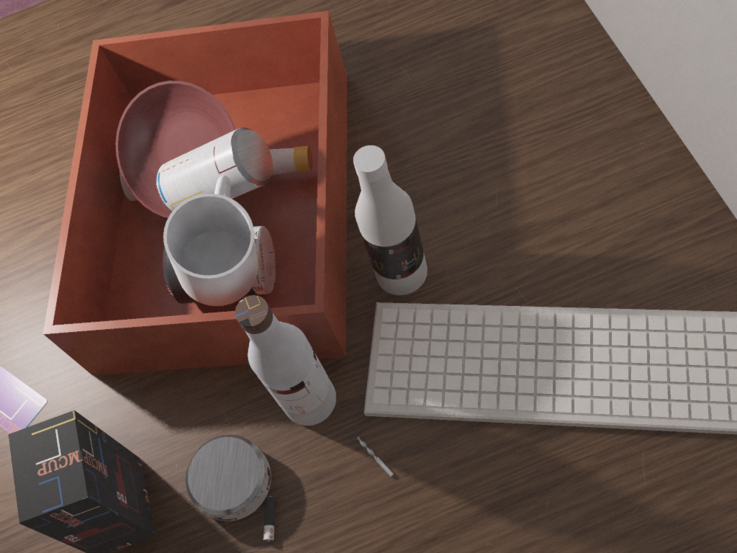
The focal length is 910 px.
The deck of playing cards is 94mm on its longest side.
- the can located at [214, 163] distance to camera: 973mm
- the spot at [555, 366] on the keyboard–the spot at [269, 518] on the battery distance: 336mm
